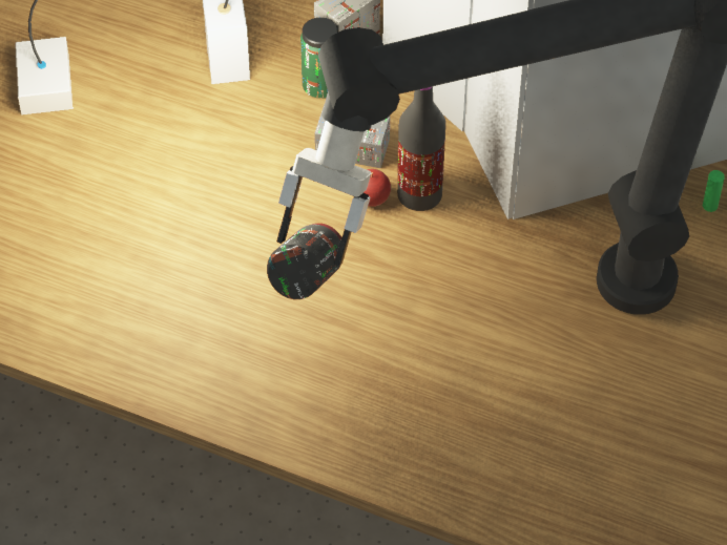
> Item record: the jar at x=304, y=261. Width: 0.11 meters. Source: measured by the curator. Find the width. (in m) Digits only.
0.11
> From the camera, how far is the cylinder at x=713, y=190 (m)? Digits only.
4.4
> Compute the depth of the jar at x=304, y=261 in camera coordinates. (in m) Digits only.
3.92
